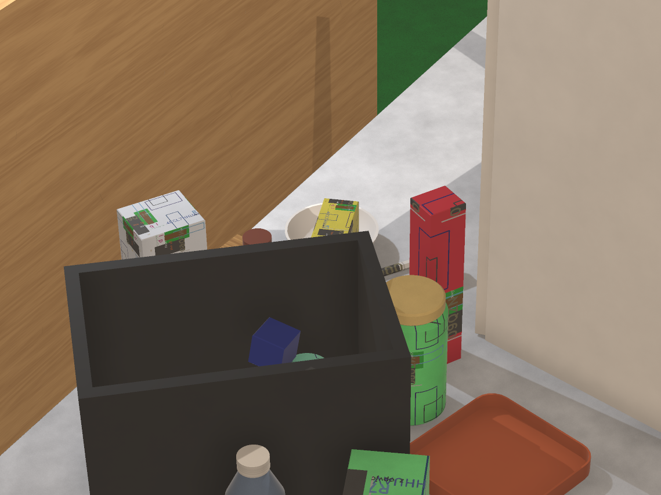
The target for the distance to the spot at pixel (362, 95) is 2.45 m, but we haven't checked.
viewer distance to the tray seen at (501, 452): 1.92 m
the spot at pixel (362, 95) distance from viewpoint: 3.09 m
